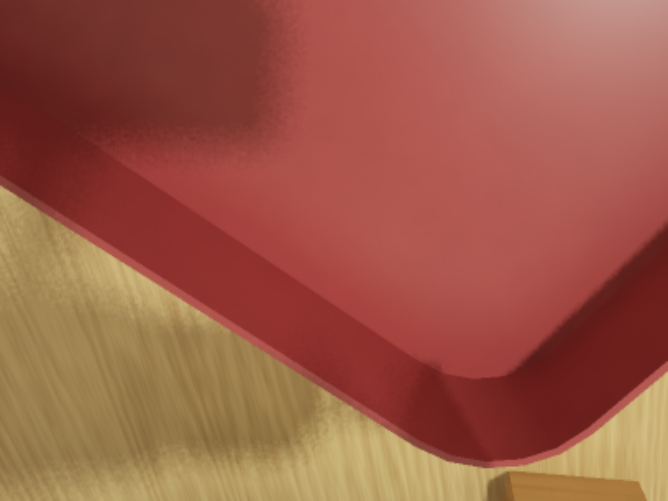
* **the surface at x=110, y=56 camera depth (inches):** 6.2
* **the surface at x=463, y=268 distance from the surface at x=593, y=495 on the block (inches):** 3.7
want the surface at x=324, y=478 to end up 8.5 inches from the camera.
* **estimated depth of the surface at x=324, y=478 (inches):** 8.4
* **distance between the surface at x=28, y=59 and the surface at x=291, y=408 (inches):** 5.1
